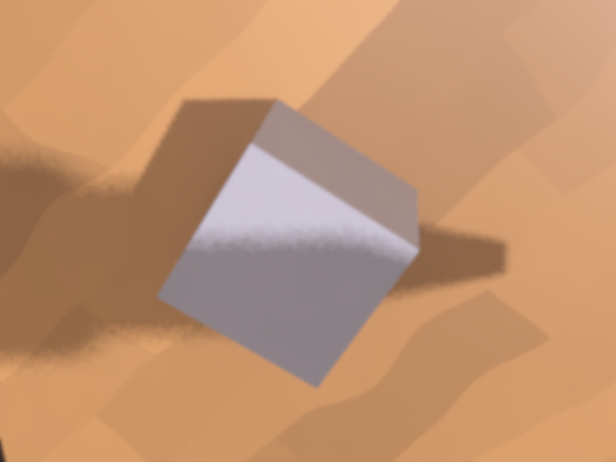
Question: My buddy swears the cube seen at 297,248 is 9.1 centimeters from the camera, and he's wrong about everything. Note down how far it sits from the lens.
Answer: I'd say 12.4 centimeters.

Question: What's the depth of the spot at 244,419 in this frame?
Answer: 16.7 centimeters.

